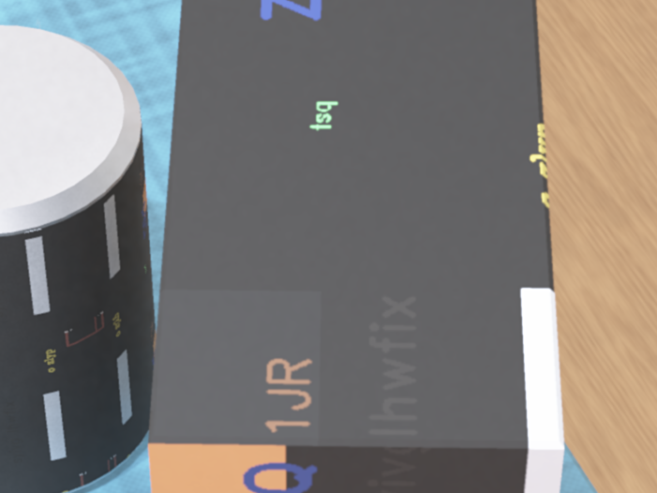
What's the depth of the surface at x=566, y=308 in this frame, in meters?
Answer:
1.8m
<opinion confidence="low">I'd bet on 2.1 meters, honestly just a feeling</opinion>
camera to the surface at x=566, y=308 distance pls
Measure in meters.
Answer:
1.8m
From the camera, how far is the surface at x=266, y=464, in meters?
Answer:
0.37m
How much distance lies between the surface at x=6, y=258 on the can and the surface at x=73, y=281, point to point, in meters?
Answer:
0.021m
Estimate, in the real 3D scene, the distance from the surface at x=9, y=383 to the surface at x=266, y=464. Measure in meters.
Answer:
0.298m
